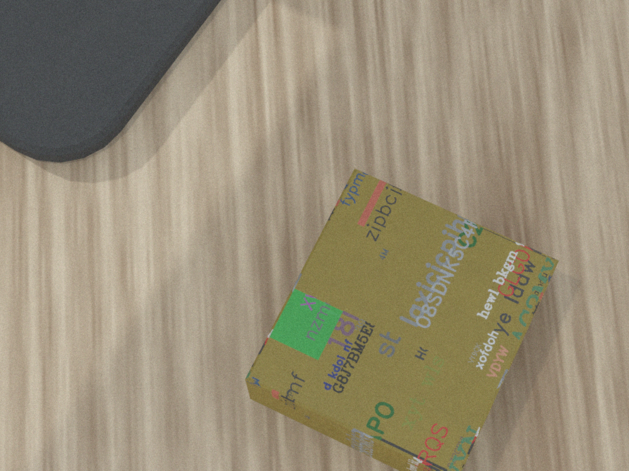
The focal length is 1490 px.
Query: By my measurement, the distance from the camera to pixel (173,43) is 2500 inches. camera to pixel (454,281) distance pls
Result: 18.2 inches
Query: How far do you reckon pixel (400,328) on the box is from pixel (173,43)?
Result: 5.2 inches
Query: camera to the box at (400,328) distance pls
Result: 18 inches
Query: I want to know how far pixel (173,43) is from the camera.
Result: 2500 inches can't be right. It looks like about 20.1 inches.
